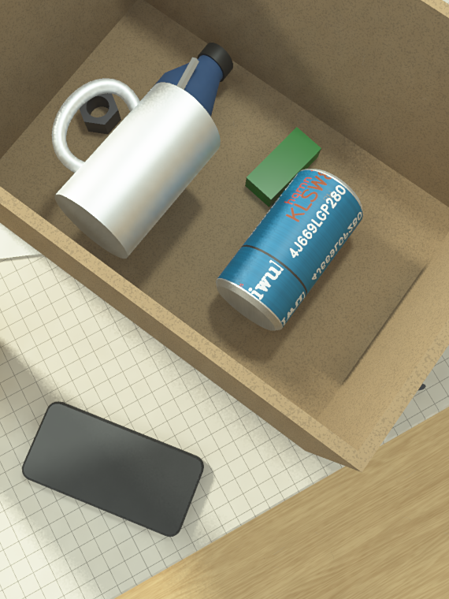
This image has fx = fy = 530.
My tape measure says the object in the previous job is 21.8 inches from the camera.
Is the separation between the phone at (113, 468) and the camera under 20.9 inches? Yes.
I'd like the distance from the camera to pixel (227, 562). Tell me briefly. Its depth is about 38.9 inches.
